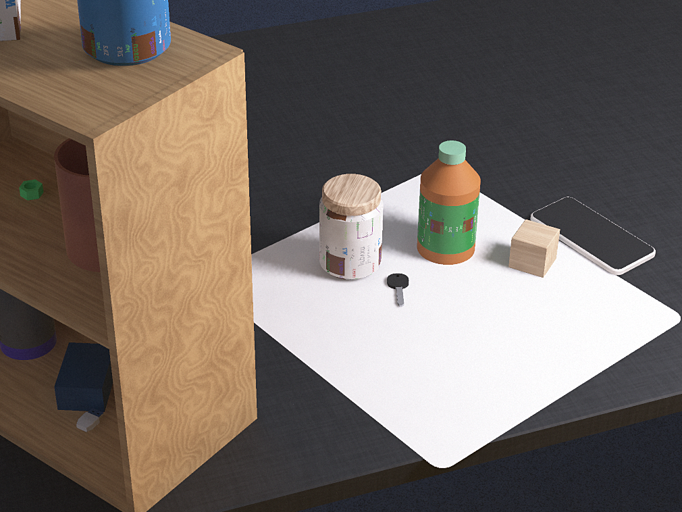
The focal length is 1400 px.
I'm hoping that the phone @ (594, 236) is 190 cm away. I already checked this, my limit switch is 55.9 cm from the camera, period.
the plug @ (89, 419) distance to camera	138.1 cm
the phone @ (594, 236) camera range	165.4 cm
